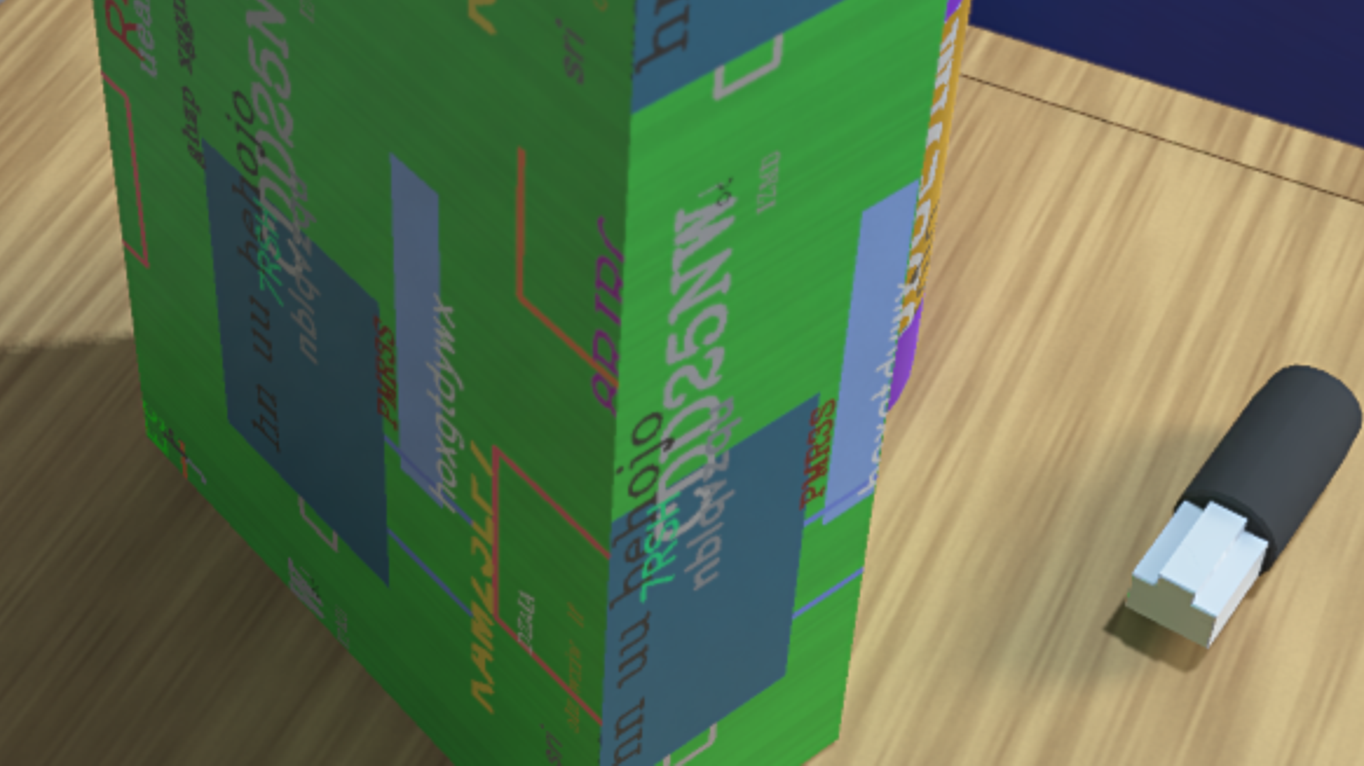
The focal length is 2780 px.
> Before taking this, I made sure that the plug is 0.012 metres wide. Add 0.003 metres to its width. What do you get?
0.015 metres
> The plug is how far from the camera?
0.311 metres
